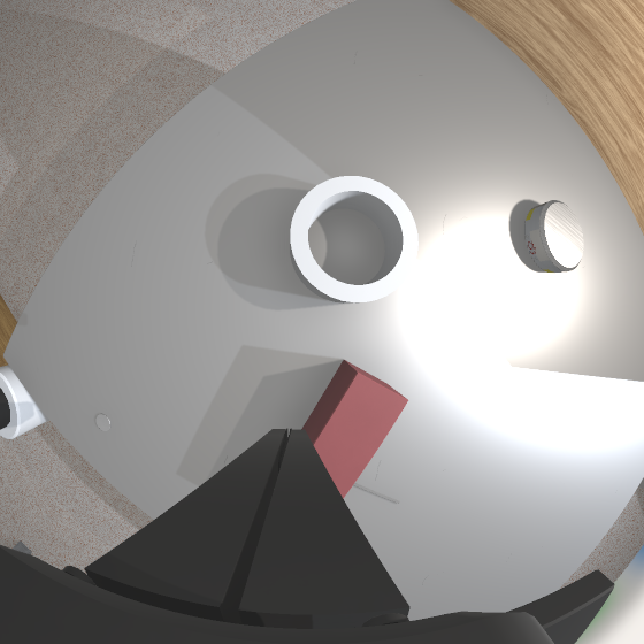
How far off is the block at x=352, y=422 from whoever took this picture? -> ~23.2 centimetres
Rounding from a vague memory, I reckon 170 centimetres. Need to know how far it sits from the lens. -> ~23.2 centimetres
